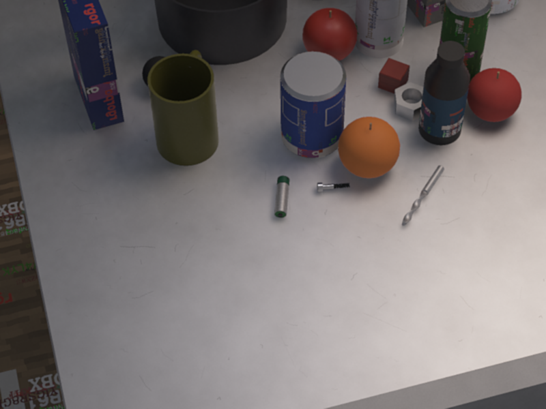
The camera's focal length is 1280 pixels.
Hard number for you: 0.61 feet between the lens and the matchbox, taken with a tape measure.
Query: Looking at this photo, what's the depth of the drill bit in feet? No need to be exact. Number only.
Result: 5
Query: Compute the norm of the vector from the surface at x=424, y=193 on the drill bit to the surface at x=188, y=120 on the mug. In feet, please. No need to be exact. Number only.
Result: 1
